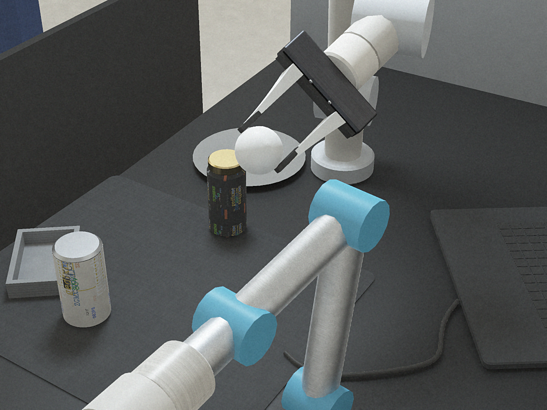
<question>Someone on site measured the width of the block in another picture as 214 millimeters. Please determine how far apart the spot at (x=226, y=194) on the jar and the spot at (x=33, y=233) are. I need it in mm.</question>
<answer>304 millimeters</answer>
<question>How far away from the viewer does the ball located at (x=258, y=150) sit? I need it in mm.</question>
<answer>979 millimeters</answer>
